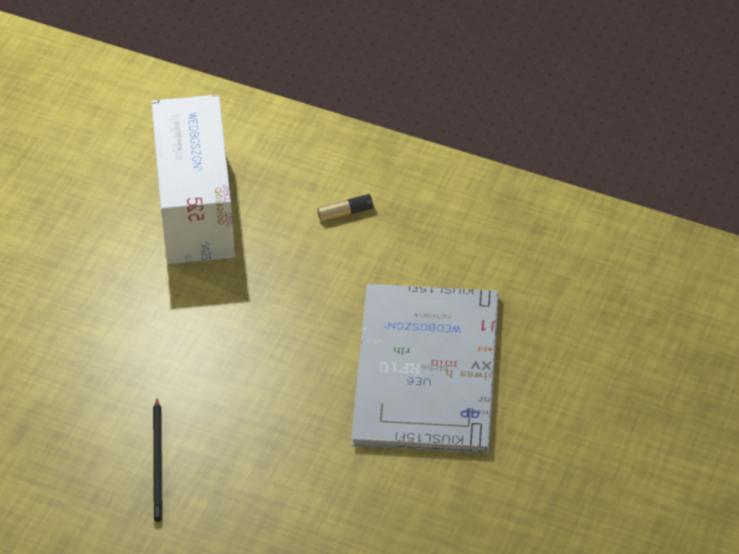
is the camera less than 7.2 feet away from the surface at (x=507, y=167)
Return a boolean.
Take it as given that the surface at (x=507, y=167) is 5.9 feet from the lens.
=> true
